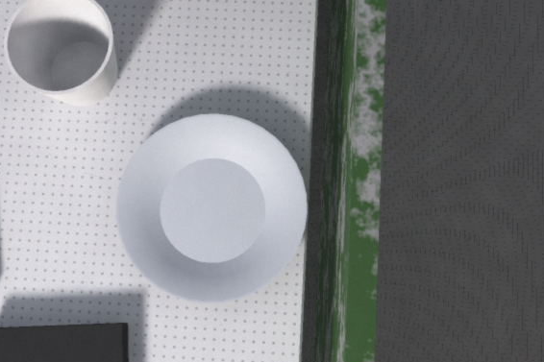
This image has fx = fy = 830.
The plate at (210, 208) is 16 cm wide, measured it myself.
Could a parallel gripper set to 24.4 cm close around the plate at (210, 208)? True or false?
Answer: true
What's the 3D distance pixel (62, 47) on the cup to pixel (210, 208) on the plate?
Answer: approximately 19.8 cm
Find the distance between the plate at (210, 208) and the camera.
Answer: approximately 70.9 cm
